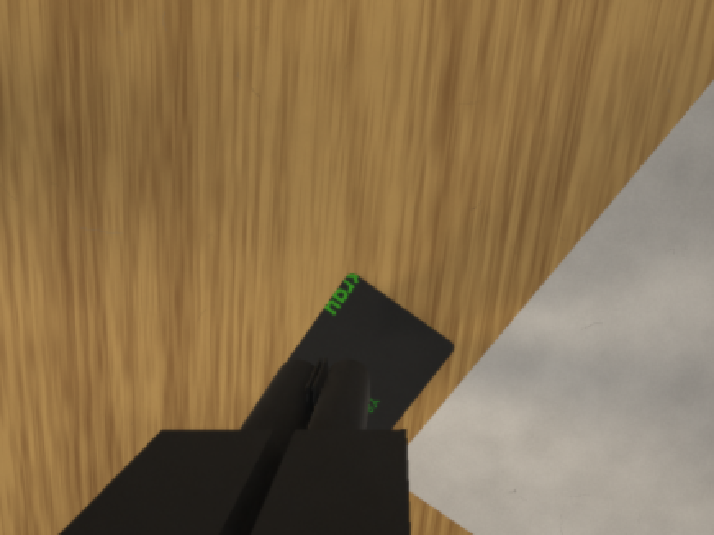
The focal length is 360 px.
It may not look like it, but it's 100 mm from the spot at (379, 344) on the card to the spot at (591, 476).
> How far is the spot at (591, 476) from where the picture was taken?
128 mm from the camera.
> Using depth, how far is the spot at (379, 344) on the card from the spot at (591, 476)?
100 mm
